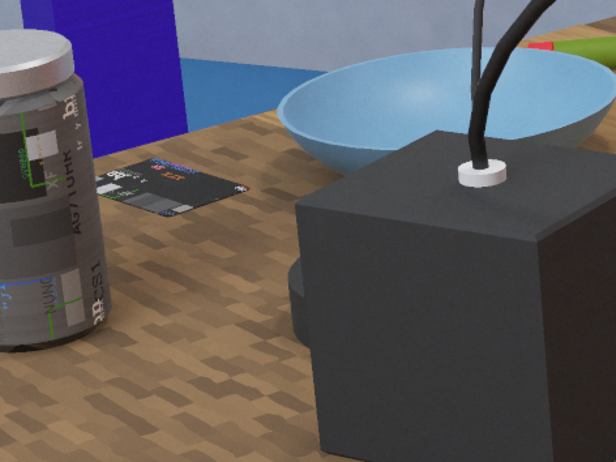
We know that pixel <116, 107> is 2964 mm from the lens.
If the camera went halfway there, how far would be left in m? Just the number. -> 1.482
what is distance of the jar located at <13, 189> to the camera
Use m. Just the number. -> 1.249
